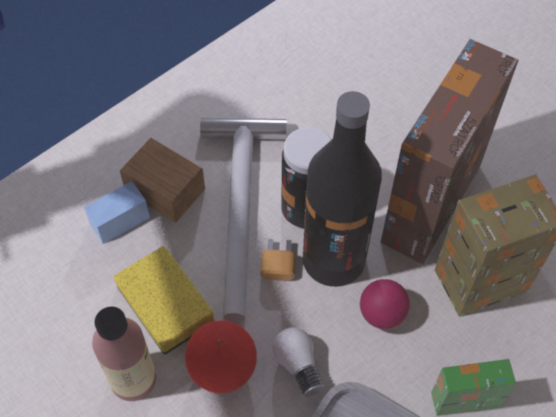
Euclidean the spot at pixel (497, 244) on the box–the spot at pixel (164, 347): 376 millimetres.
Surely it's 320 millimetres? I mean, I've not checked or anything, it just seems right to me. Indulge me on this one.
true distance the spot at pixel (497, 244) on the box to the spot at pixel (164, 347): 376 millimetres.
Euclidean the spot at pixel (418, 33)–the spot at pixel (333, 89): 158 millimetres.
